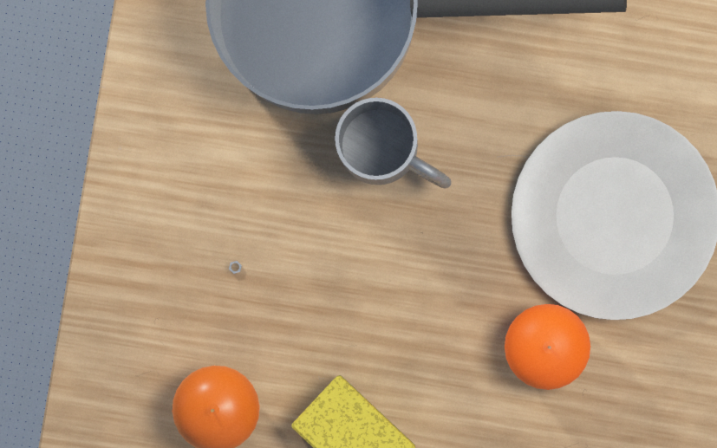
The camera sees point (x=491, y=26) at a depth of 8 ft.
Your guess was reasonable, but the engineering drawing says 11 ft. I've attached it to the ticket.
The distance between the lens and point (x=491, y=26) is 11 ft.
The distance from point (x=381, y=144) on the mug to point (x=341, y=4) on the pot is 0.5 ft.
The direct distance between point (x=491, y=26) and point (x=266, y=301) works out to 1.3 ft.
